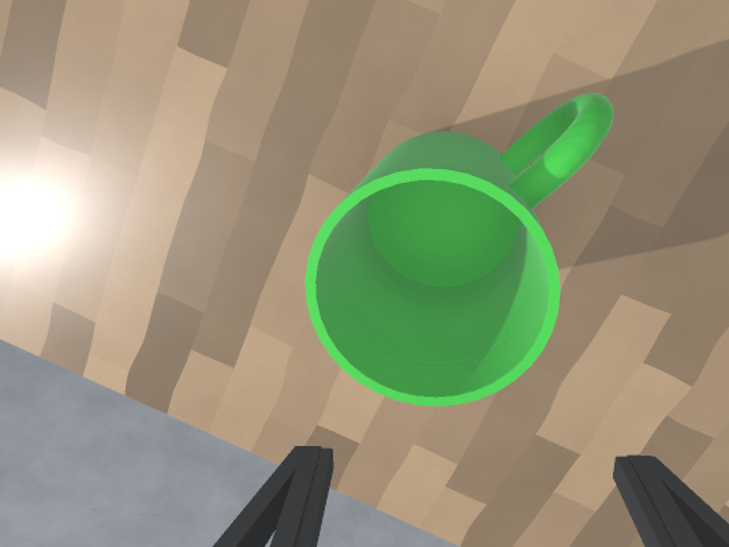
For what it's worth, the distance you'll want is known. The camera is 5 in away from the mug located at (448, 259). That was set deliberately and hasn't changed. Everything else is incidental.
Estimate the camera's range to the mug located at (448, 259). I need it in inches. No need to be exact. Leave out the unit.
5
